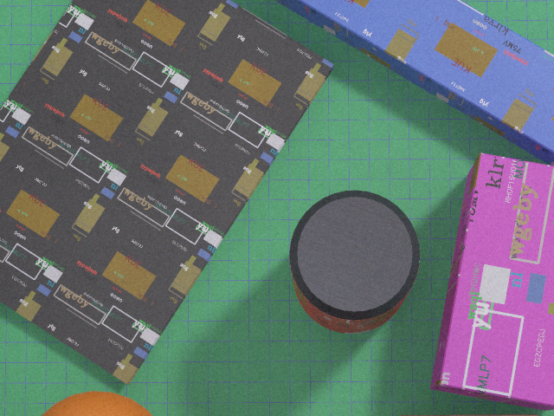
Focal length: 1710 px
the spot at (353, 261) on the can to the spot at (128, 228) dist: 17.2 cm.
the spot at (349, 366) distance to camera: 97.4 cm.
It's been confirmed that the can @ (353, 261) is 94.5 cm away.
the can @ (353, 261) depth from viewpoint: 94.5 cm.
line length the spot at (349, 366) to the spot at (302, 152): 13.8 cm.
